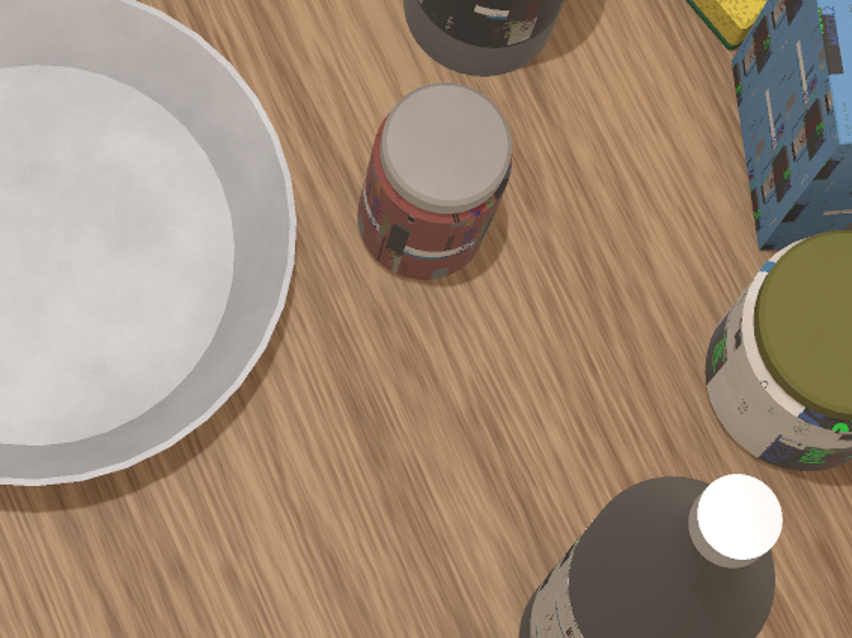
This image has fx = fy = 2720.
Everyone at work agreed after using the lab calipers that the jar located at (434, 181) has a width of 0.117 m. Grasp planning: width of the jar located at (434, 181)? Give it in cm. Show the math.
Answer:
Physical size ≈ 11.7 cm (given)
No estimate is needed, so the answer is 11.7 cm.
